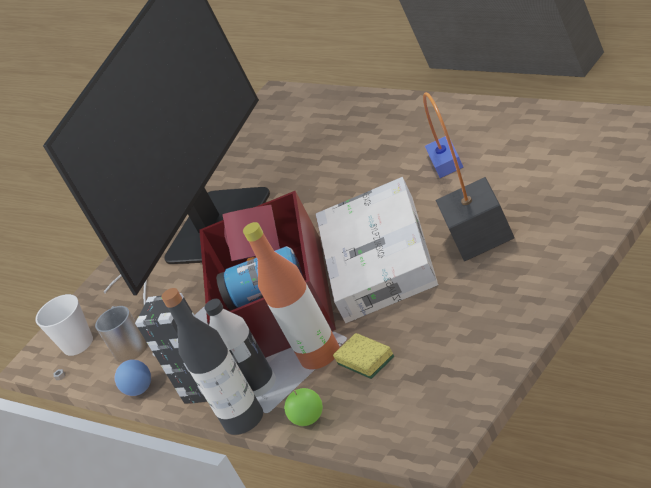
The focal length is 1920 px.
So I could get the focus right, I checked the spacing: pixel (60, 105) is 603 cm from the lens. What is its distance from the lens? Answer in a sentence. Pixel (60, 105) is at a depth of 603 cm.
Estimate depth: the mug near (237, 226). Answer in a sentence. The distance between the lens and the mug near (237, 226) is 352 cm.
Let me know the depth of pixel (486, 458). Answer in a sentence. Pixel (486, 458) sits 401 cm from the camera.
